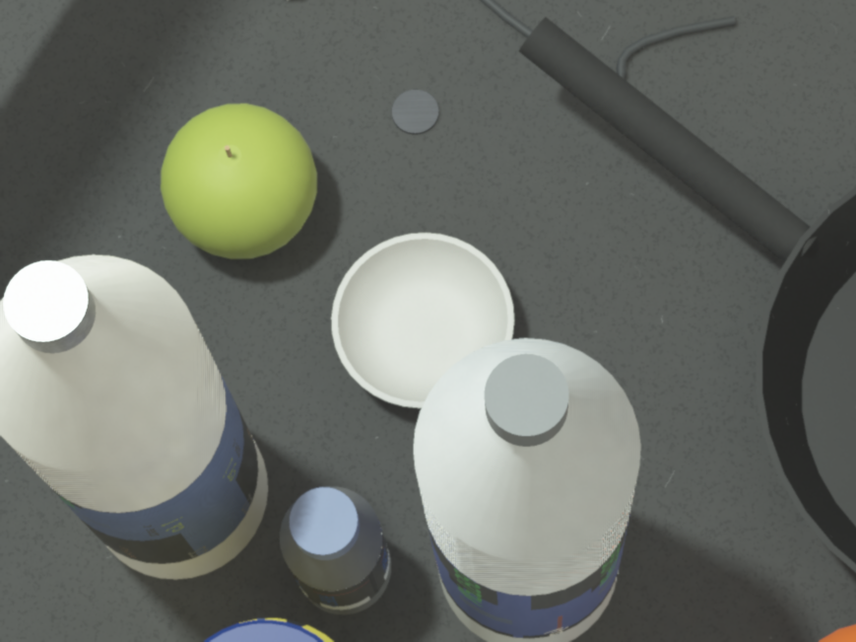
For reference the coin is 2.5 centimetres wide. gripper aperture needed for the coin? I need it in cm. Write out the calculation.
Physical size ≈ 2.5 cm, as given
There's nothing to calculate: the width is 2.5 cm.
